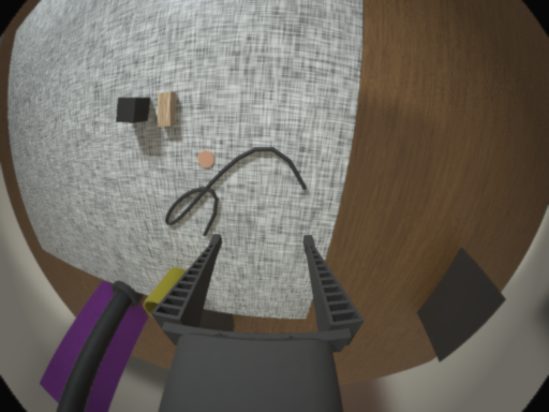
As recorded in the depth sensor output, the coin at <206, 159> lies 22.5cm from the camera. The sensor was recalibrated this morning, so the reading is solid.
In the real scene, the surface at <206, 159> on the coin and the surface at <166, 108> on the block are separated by 7.9cm, point to point.
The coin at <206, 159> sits 22.5cm from the camera.
